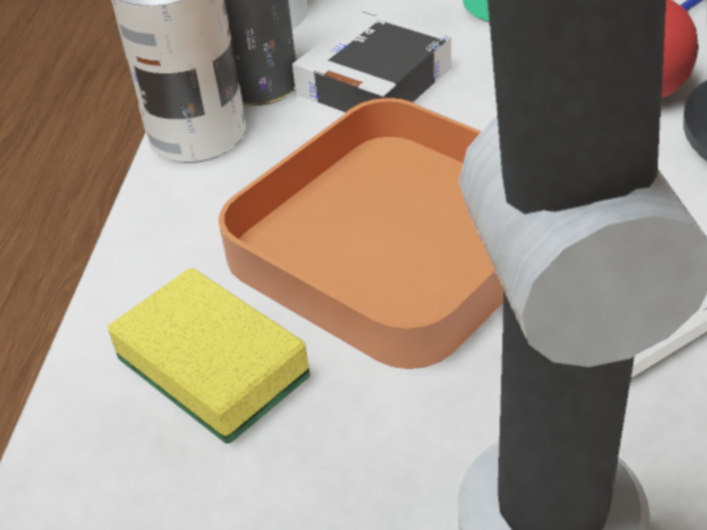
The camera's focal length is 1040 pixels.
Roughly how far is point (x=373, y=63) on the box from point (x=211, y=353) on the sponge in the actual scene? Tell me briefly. Going straight from point (x=373, y=63) on the box to point (x=211, y=353) on the sponge covers 10.6 in.
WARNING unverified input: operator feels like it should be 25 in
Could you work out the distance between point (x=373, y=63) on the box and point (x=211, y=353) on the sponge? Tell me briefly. Point (x=373, y=63) on the box and point (x=211, y=353) on the sponge are 10.6 in apart.
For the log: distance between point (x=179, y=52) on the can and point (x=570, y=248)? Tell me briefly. A string stretched from point (x=179, y=52) on the can to point (x=570, y=248) would measure 15.3 in.
